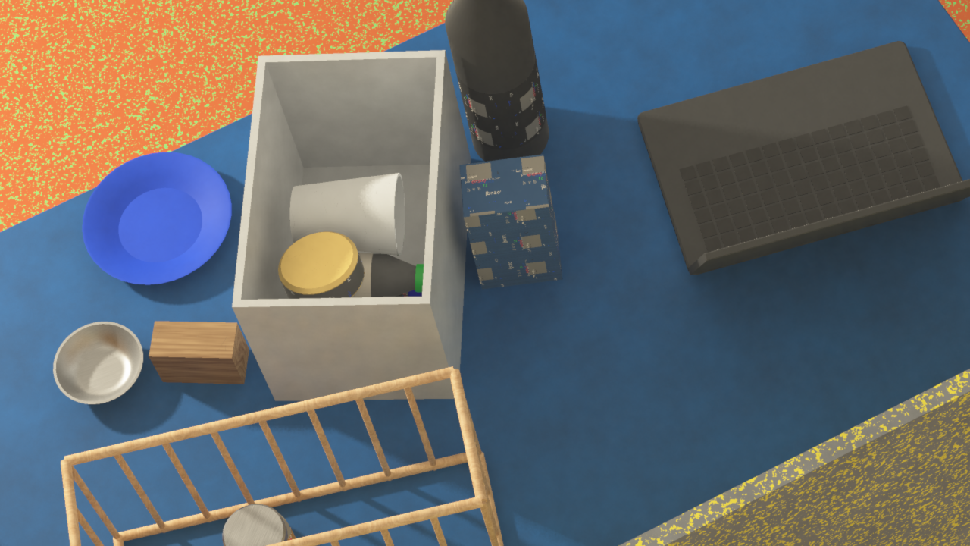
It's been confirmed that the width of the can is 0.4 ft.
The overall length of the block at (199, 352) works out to 0.5 ft.
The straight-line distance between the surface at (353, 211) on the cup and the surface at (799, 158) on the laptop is 2.3 ft.
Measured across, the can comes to 0.4 ft.
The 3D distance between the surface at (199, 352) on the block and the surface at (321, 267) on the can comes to 0.9 ft.
